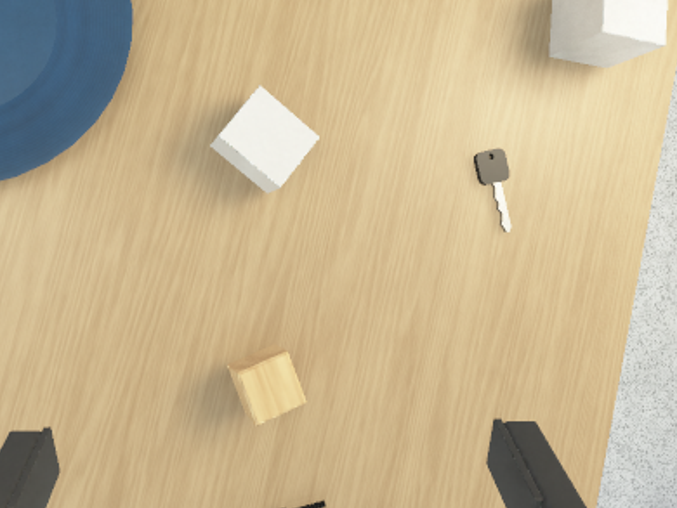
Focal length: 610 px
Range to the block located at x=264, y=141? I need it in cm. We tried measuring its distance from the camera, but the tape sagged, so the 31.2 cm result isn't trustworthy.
About 32.6 cm
